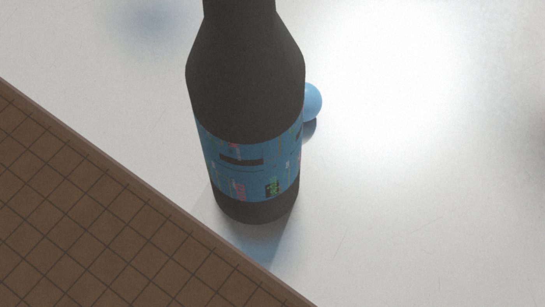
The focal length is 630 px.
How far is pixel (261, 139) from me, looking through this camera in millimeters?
~318 mm

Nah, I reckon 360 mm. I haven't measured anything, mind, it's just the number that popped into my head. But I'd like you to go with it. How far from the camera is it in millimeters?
~318 mm

